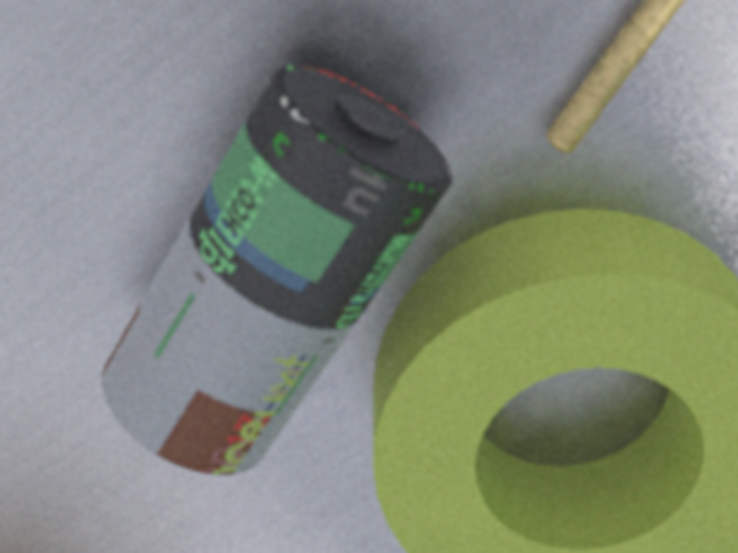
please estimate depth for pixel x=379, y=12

141 millimeters

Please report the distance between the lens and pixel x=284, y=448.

175 millimeters

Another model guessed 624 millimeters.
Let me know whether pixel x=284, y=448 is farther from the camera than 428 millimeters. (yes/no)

No

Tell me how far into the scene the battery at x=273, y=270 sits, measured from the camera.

130 millimeters

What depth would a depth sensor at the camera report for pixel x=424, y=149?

139 millimeters

